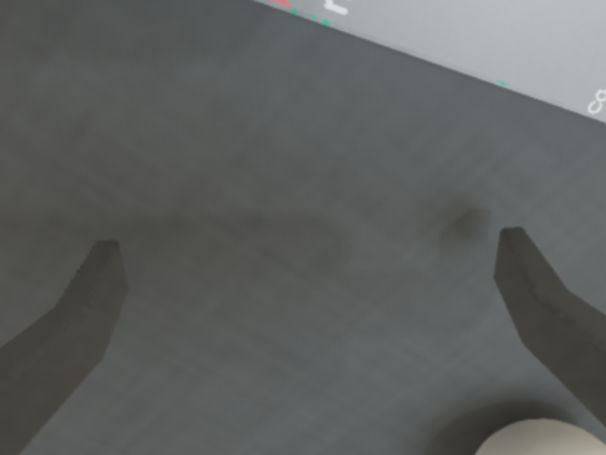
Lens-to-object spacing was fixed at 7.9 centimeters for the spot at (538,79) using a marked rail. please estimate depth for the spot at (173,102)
9.8 centimeters.
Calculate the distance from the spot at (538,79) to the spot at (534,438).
8.1 centimeters.
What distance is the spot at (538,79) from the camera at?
7.9 centimeters.
